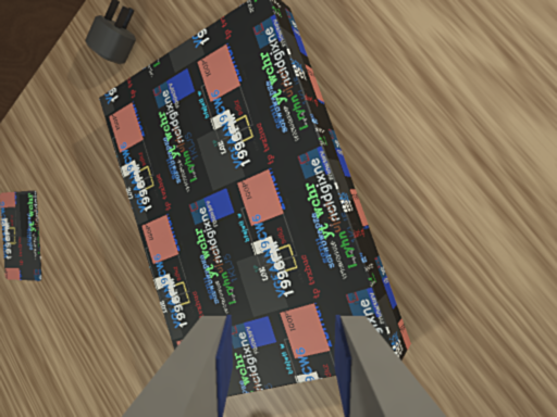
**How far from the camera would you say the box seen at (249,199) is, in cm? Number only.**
28.1

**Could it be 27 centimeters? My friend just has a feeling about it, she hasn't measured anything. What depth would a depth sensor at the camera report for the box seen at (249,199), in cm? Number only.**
28.1

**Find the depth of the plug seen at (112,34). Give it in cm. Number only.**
33.9

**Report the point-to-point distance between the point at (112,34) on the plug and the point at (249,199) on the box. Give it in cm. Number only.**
17.6

